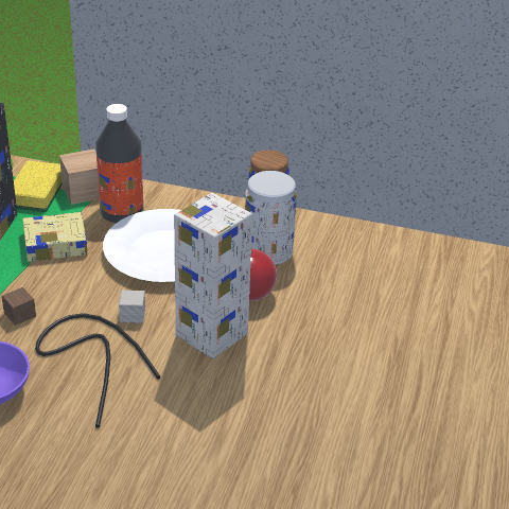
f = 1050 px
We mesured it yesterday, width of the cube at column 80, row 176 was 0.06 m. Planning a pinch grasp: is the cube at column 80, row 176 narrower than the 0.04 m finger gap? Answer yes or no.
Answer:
no
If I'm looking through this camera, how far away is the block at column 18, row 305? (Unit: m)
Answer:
about 1.48 m
